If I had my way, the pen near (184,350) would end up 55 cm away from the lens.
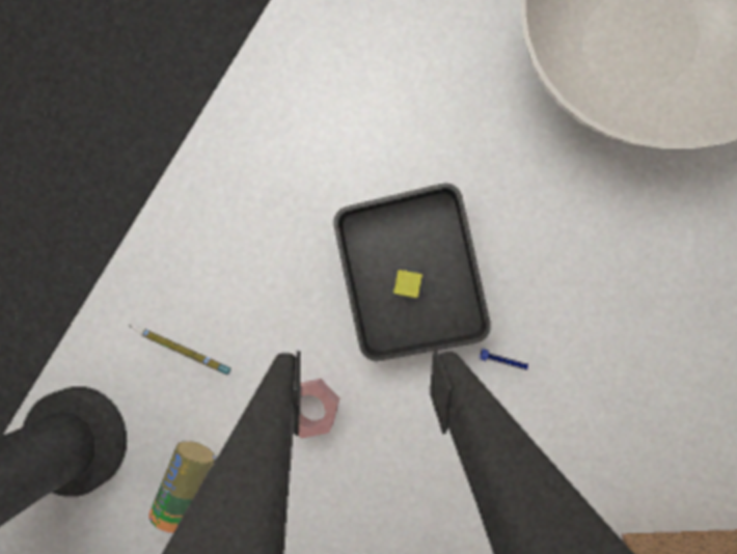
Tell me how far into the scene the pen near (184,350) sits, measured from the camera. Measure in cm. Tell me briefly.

Measured from the camera, the pen near (184,350) is 41 cm away.

